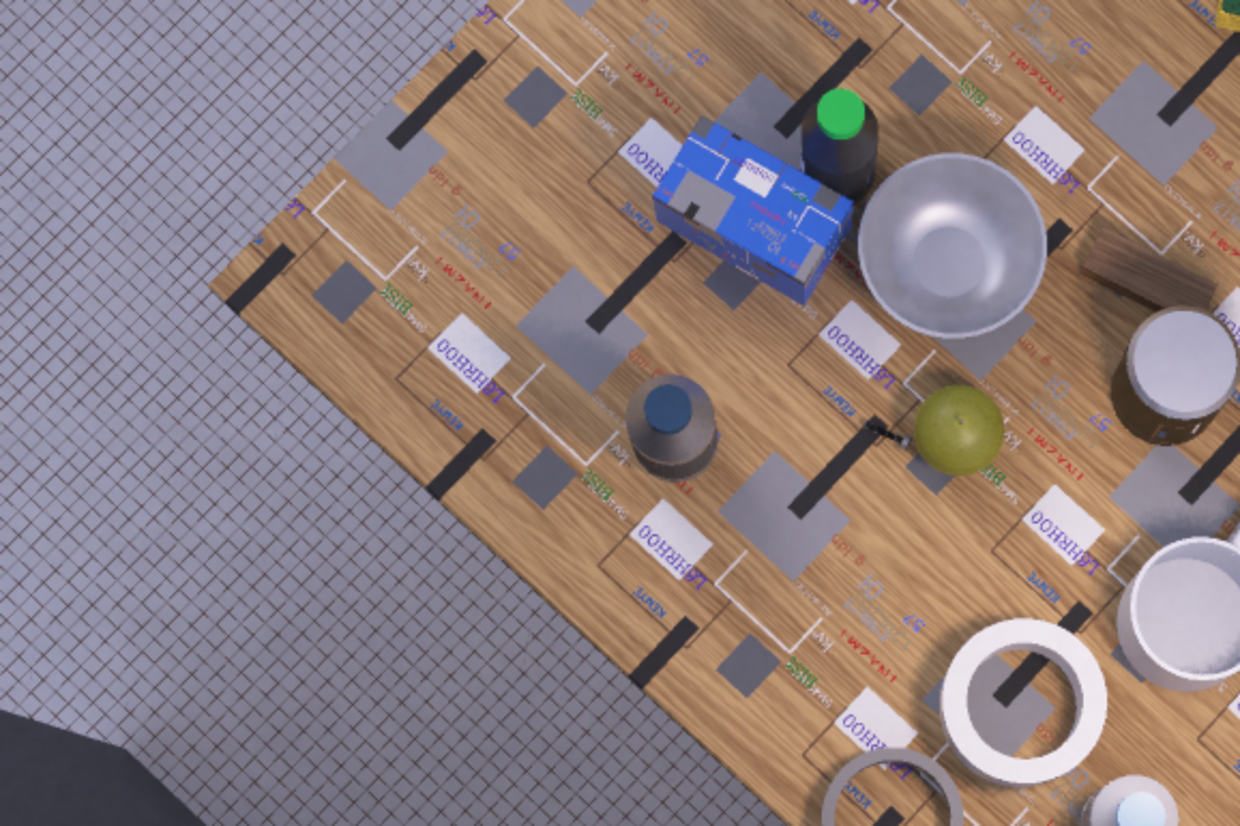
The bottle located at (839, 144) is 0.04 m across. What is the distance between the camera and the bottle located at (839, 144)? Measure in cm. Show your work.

Real span ≈ 4.0 cm (your figure)
Endpoints: (802, 141), (876, 148)
Span in the image = sqrt((876 - 802)^2 + (148 - 141)^2) = 74 px
Focal length ≈ 3000 px
Distance from the camera = focal length * real span / span in the image = 3000 * 4.0 / 74 = 162.2 cm
